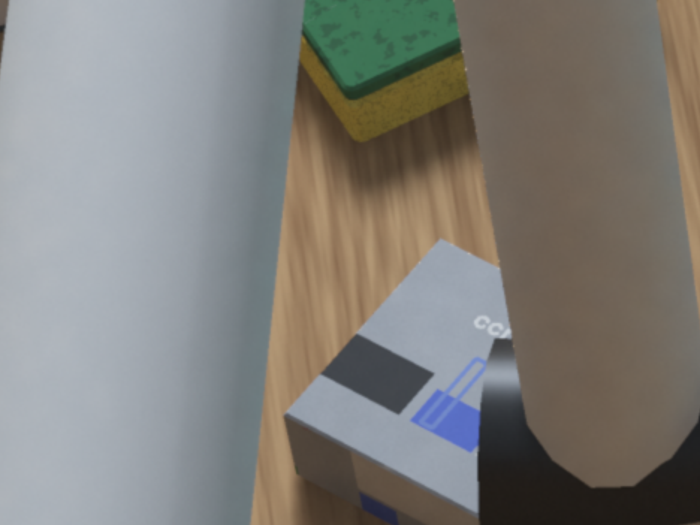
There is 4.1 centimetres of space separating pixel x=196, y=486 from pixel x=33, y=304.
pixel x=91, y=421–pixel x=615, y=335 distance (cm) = 63.5
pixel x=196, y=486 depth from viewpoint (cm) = 100.8
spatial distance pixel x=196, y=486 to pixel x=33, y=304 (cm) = 4.1
